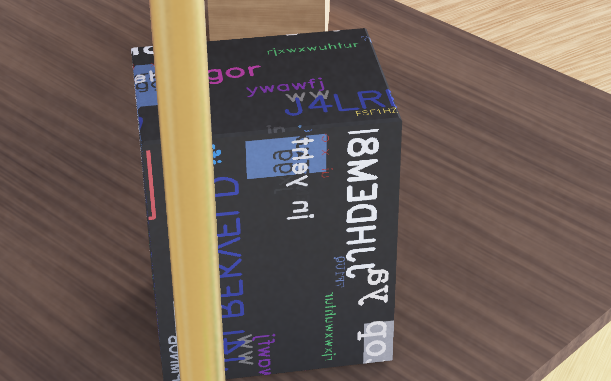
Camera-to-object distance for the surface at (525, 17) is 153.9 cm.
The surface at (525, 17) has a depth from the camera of 153.9 cm.
